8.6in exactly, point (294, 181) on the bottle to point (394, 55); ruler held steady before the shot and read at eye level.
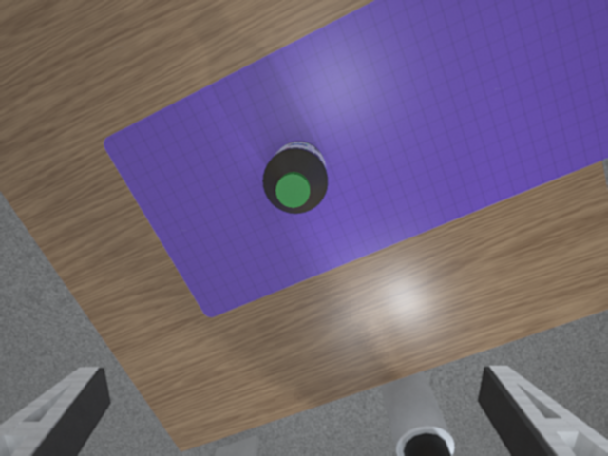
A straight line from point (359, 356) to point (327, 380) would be 2.6in long.
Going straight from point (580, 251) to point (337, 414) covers 61in.
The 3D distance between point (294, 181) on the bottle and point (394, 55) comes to 8.6in.
